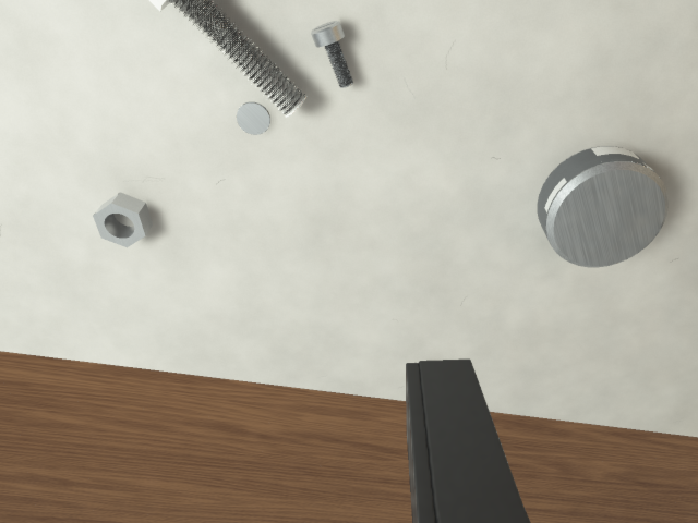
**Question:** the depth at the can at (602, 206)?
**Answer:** around 373mm

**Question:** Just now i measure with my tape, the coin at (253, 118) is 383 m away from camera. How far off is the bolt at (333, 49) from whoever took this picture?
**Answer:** around 344mm

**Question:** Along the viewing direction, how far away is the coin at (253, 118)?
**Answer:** It looks closer to 383mm, so I'd double-check that 383 m.

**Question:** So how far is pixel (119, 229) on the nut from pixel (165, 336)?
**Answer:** around 111mm

